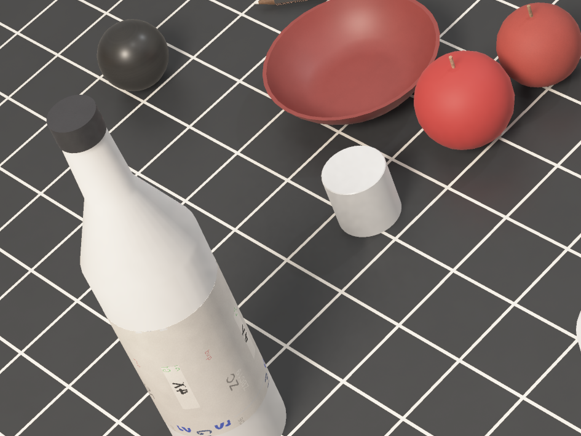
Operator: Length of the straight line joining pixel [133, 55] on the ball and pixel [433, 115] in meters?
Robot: approximately 0.3 meters
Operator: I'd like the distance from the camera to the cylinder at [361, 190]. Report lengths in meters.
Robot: approximately 1.4 meters
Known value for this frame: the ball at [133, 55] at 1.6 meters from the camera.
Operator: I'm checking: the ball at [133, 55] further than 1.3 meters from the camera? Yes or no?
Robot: yes
